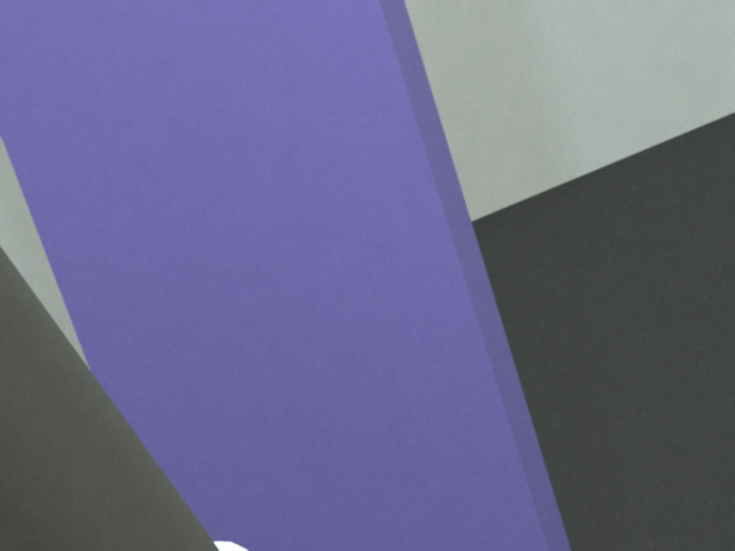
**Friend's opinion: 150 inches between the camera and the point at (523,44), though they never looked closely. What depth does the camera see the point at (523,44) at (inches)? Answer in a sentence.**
The depth is 115.2 inches.

